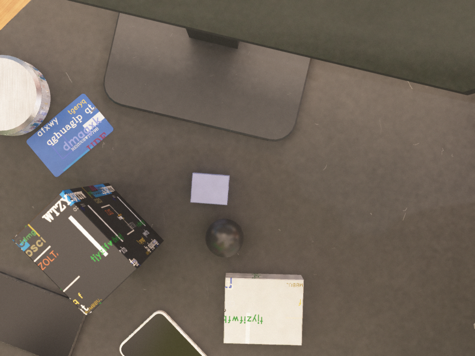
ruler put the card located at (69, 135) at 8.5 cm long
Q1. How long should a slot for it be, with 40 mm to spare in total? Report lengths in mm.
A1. 125 mm.

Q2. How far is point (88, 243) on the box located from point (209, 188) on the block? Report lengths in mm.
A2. 171 mm.

